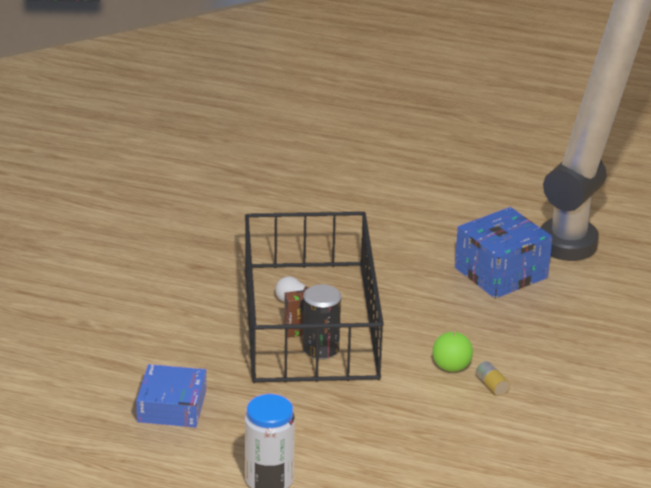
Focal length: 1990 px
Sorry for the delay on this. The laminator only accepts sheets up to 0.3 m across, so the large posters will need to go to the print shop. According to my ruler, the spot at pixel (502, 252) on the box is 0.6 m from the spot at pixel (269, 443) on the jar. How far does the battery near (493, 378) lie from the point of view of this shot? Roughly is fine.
2.9 m
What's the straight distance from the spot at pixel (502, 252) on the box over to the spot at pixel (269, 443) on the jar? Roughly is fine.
0.6 m
